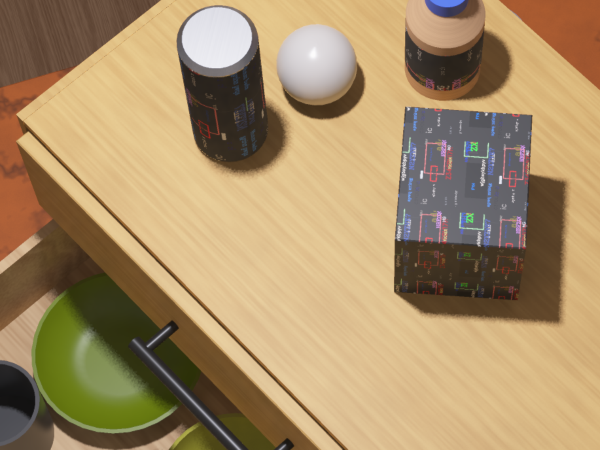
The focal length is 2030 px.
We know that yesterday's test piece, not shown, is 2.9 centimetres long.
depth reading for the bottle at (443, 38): 137 centimetres.
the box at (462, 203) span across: 8 centimetres.
